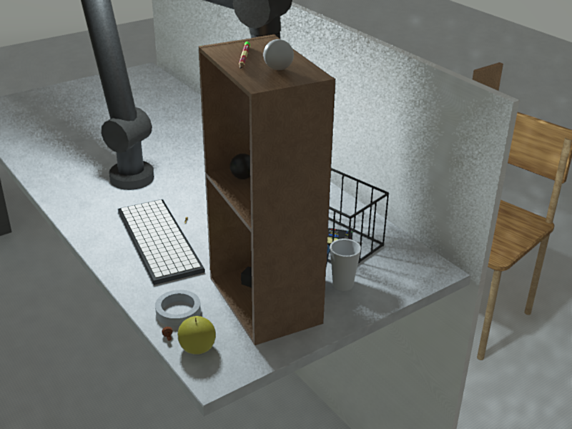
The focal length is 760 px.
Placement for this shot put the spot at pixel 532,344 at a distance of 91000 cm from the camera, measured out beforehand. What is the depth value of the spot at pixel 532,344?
Roughly 304 cm. The 91000 cm figure must have the wrong number or unit.
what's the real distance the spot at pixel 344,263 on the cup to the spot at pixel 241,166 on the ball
around 34 cm
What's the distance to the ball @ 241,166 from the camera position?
around 162 cm
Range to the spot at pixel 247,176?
around 164 cm
